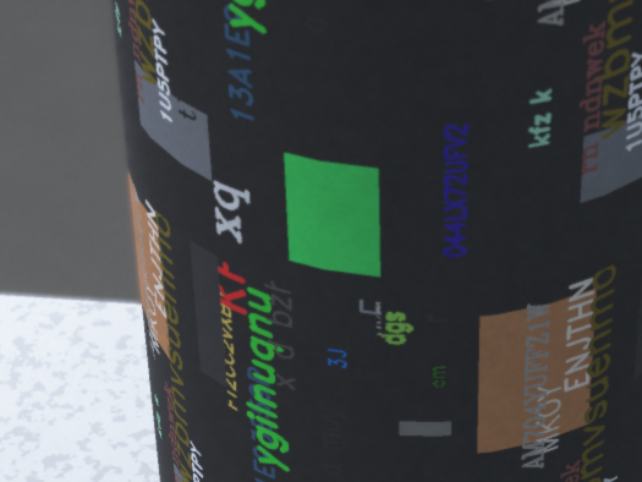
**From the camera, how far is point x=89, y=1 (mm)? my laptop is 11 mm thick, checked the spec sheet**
1582 mm

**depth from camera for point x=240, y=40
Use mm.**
208 mm

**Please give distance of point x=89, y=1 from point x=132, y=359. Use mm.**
1271 mm

